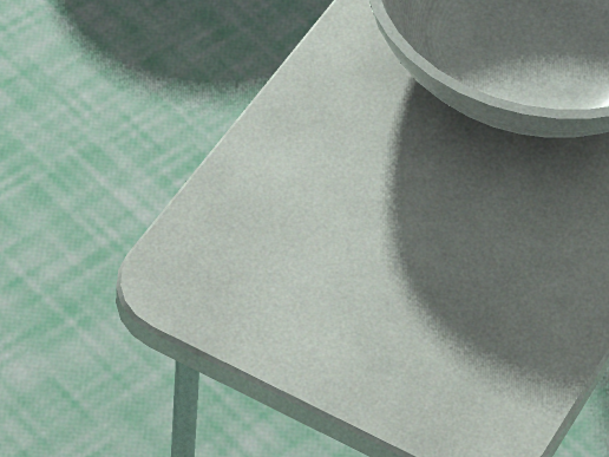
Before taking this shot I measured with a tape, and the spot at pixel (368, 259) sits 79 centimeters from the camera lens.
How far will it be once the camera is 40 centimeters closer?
39 centimeters
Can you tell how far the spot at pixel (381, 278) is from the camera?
78.6 centimeters
